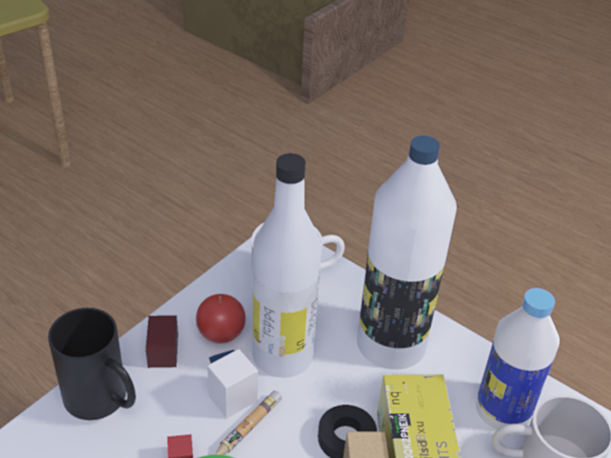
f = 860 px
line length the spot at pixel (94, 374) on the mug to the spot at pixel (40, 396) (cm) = 88
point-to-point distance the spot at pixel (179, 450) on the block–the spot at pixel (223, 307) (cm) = 19
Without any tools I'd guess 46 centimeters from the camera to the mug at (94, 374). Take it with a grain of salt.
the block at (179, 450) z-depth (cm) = 93
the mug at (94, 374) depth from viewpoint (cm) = 93
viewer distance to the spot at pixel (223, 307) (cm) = 105
